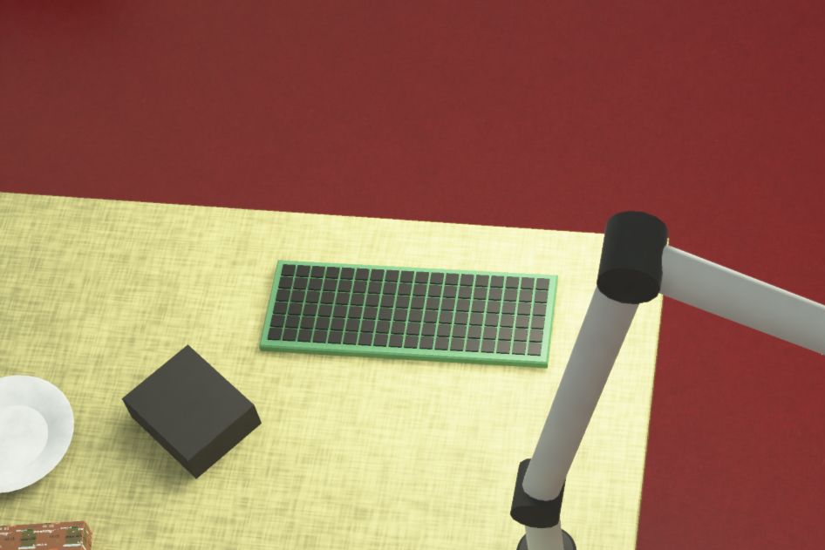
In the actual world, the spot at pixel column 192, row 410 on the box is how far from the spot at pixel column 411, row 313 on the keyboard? 1 foot.
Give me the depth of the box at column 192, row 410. 6.8 feet.
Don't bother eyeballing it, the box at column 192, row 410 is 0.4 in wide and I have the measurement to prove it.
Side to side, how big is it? It looks closer to 0.4 feet, so I'd double-check that 0.4 in.
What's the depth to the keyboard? 7 feet.
